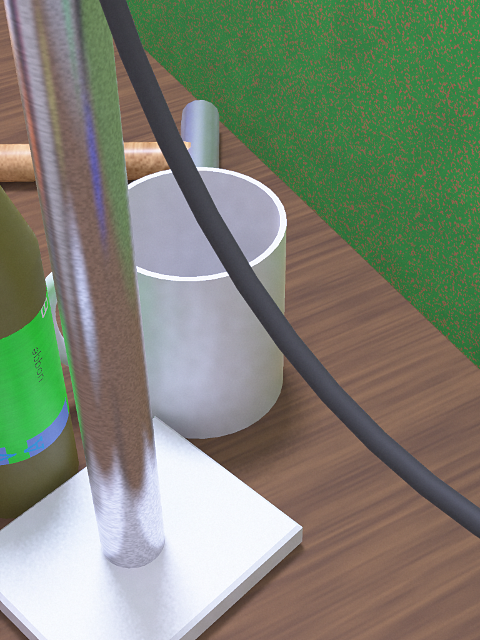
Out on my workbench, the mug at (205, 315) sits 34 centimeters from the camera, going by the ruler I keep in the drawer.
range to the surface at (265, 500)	35 centimeters
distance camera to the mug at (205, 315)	34 centimeters
